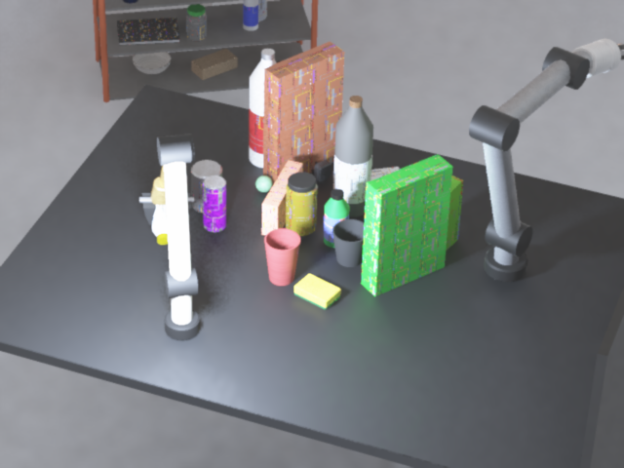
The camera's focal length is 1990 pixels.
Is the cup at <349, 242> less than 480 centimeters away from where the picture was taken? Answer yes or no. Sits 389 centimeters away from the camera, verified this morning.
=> Yes.
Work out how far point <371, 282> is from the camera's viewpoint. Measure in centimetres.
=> 386 centimeters from the camera.
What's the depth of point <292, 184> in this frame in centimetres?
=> It's 395 centimeters away.
